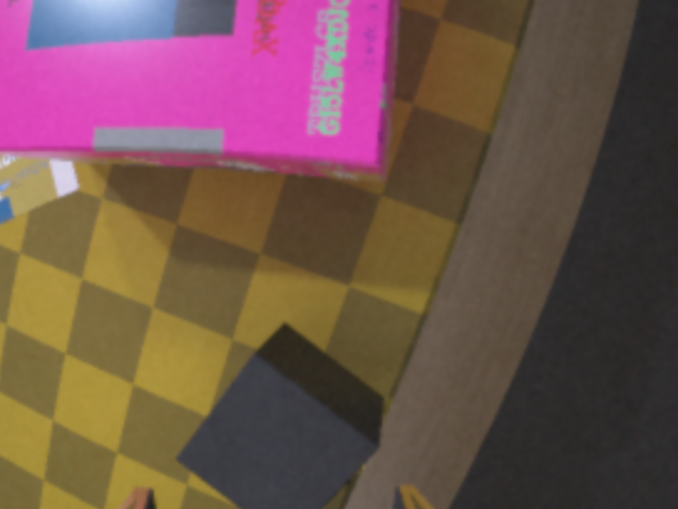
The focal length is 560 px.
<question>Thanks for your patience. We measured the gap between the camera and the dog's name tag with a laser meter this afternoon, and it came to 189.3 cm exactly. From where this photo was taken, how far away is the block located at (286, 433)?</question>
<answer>12 cm</answer>
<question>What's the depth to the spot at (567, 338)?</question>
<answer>63.3 cm</answer>
